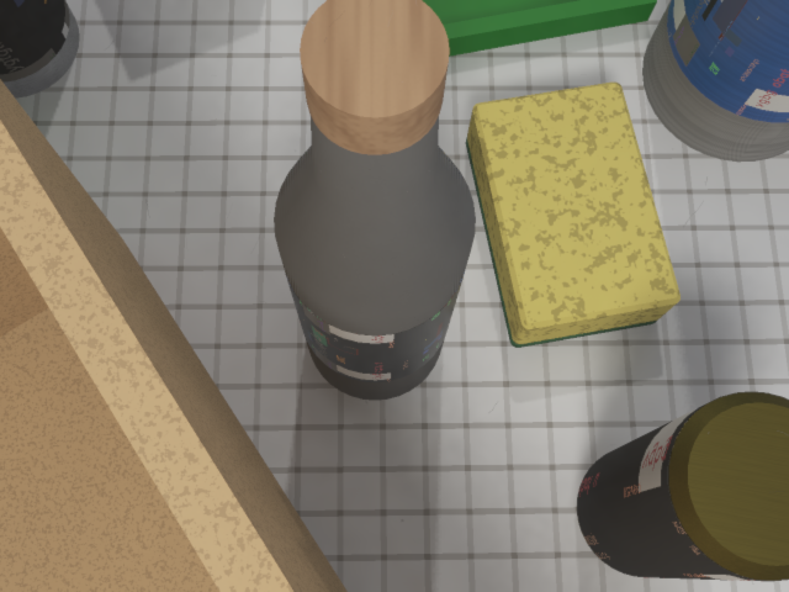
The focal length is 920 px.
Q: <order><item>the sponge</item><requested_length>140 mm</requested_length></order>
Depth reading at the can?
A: 257 mm
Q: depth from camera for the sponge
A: 386 mm
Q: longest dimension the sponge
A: 107 mm
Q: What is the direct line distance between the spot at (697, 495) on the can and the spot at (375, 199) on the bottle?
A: 124 mm
